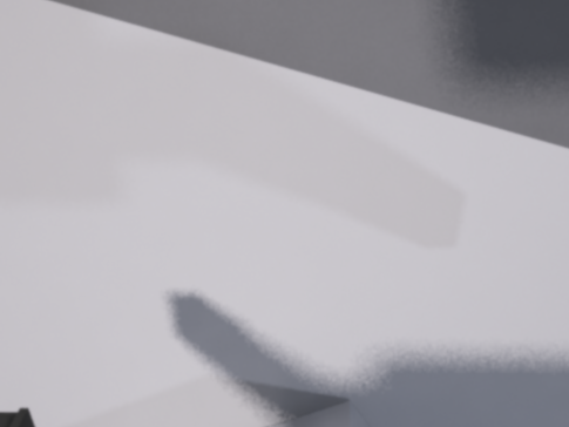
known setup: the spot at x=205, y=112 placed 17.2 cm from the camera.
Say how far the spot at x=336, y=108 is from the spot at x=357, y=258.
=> 5.1 cm
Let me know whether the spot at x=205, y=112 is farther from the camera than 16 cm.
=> Yes
